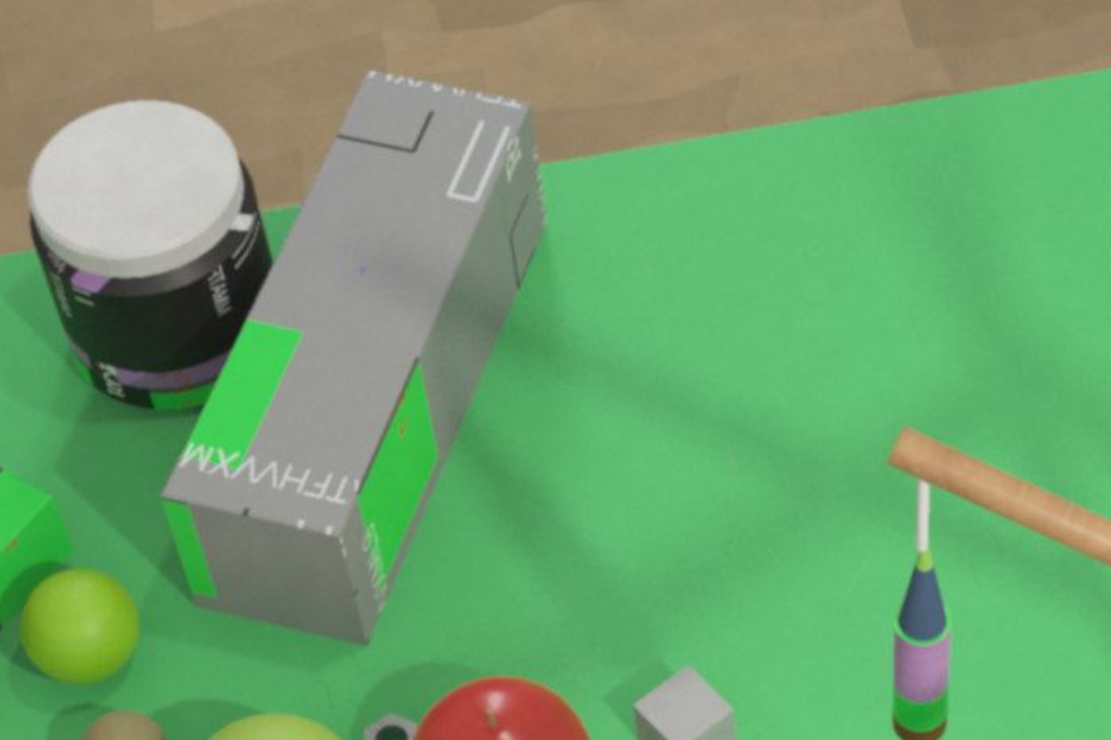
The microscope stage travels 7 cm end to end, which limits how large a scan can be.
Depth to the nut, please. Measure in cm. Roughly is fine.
113
